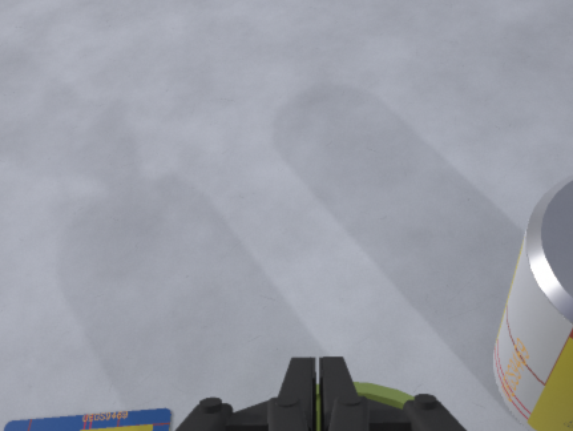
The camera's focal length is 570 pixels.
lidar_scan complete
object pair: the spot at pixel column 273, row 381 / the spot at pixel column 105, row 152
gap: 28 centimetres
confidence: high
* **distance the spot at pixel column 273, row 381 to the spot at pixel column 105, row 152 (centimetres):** 28
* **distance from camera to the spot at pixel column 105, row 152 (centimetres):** 54
